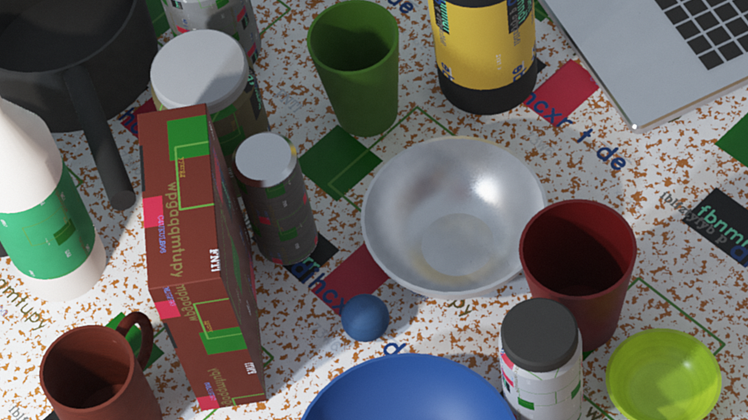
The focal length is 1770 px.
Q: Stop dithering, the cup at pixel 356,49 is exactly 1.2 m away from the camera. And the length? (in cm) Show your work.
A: Distance = 120.0 cm (your figure)
Edge pixels: (353, 0), (353, 135)
Size in the image = 135 - 0 = 135 px
Physical size = distance * size in the image / focal length = 120.0 * 135 / 1770 = 9.2 cm
